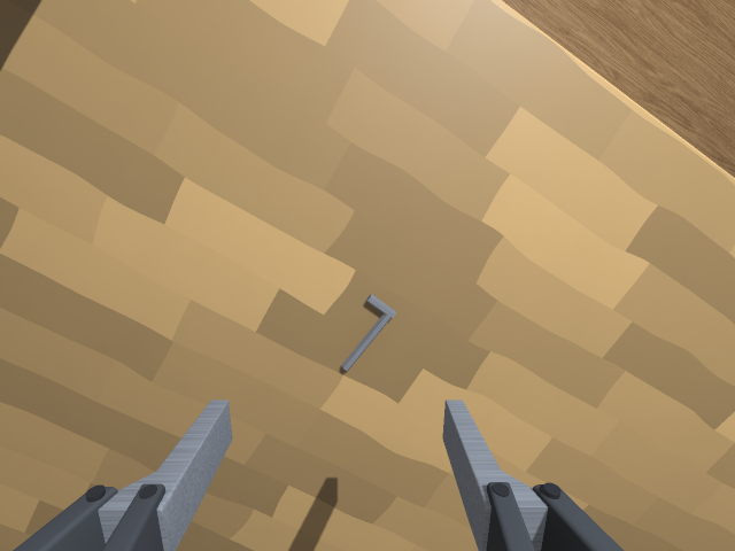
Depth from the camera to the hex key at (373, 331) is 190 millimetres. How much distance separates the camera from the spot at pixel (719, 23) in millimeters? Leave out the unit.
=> 768
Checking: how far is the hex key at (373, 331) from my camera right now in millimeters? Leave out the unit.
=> 190
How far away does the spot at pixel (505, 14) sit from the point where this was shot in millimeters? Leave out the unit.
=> 158
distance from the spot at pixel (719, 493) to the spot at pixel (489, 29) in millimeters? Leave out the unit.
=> 311
